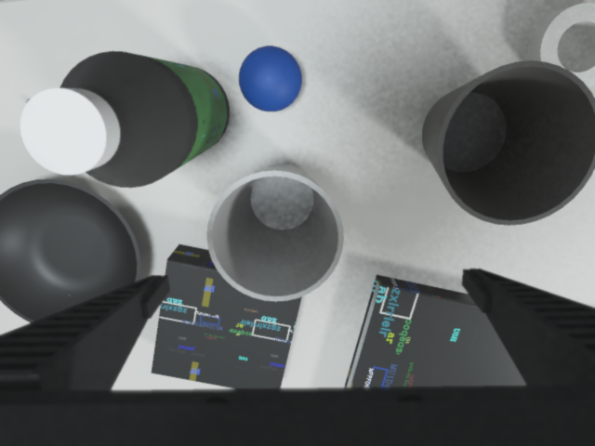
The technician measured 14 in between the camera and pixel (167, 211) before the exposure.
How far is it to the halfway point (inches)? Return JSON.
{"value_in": 7}
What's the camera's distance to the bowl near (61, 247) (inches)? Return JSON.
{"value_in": 14.2}
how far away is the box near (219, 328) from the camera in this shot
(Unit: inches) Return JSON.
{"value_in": 13.5}
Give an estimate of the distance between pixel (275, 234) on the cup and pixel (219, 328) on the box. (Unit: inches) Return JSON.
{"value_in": 3.2}
